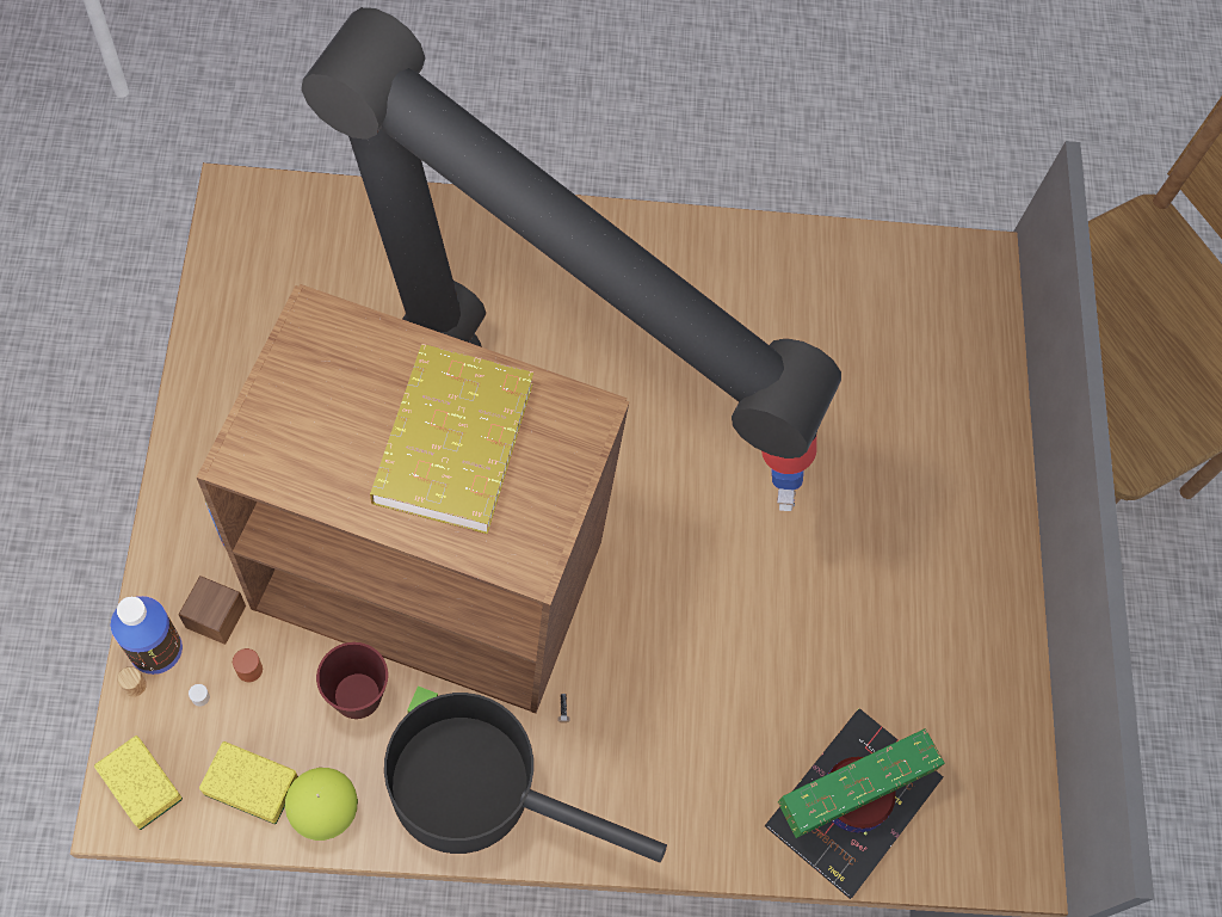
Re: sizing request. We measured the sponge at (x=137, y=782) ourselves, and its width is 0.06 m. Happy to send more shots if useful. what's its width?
0.06 m.
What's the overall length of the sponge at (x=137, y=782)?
0.1 m.
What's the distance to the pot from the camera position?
1.83 m.
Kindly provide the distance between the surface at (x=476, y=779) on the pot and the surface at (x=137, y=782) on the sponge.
0.39 m.
